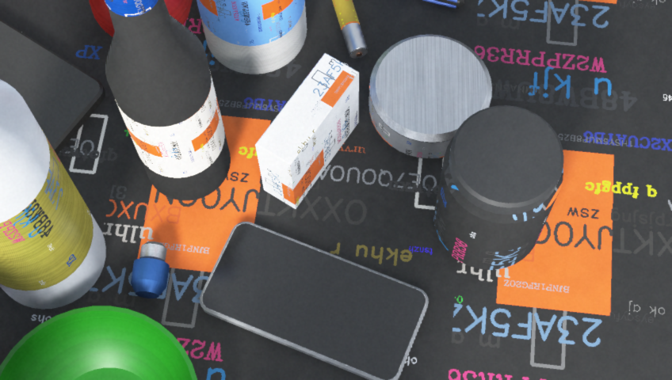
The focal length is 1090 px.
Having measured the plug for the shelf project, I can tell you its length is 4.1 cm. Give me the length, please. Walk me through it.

Real size ≈ 4.1 cm (as stated)
Answer: 4.1 cm
